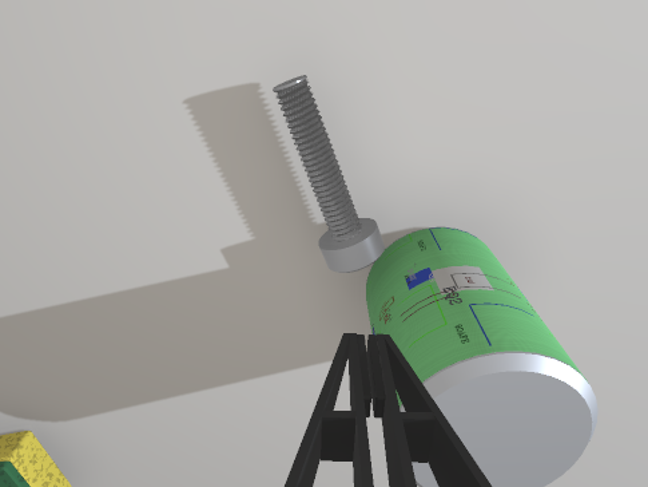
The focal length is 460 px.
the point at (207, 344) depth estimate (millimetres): 273
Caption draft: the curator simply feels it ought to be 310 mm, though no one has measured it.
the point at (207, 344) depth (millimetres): 273
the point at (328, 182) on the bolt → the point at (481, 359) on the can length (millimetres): 102
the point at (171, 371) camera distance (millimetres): 281
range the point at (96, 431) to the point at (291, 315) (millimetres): 160
